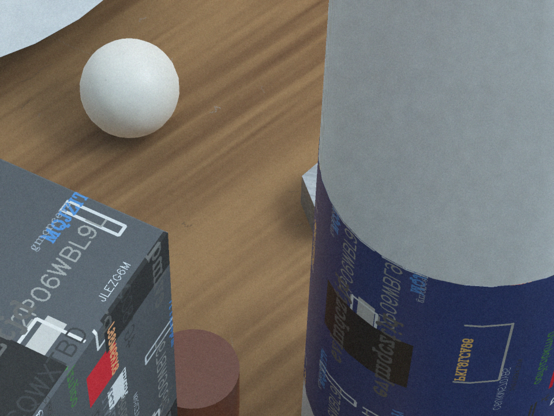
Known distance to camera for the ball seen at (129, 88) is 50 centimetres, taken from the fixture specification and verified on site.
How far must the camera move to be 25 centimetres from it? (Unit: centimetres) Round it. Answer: 25
